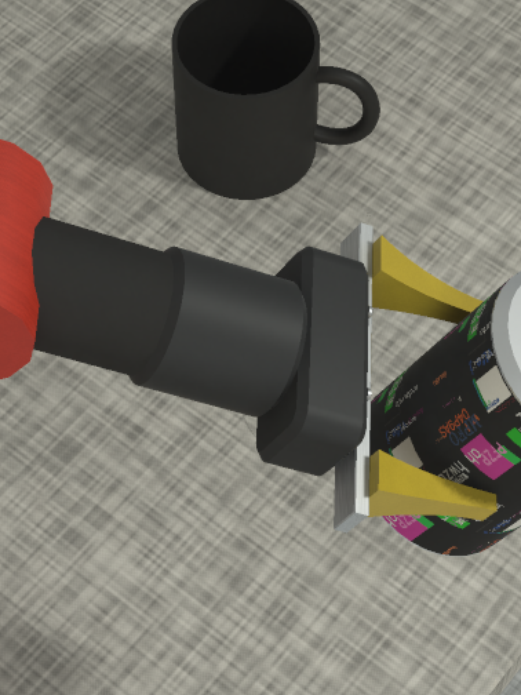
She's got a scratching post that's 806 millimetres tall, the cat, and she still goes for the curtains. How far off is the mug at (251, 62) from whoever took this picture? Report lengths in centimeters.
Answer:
Depth: 113.8 cm.
